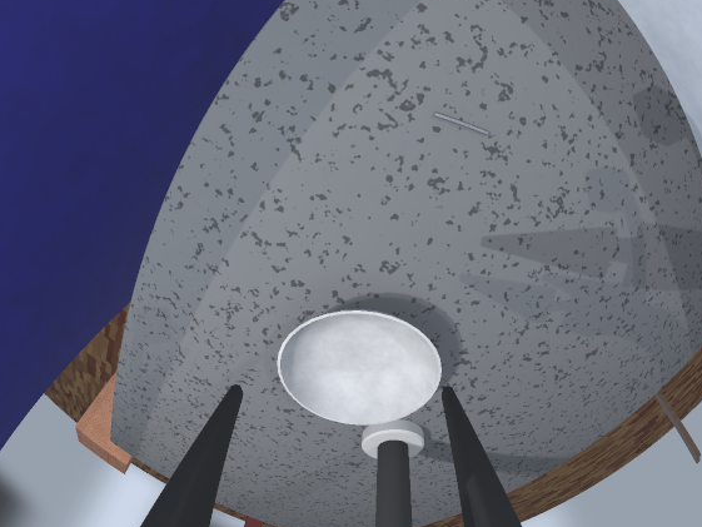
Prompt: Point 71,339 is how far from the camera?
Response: 61 cm

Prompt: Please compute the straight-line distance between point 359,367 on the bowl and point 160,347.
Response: 27 cm

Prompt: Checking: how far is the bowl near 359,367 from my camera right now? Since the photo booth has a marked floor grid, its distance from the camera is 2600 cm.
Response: That 2600 cm doesn't fit this picture. I'd estimate 34 cm.

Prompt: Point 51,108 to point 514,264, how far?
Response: 59 cm

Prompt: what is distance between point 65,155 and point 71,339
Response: 59 cm

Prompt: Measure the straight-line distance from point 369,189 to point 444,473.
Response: 51 cm

